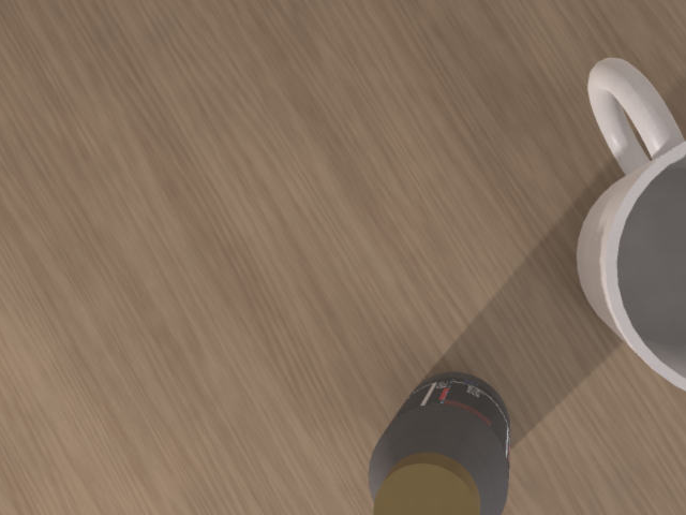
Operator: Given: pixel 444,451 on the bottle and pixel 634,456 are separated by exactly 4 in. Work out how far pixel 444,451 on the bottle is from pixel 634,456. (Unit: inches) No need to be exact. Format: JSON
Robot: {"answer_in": 4}
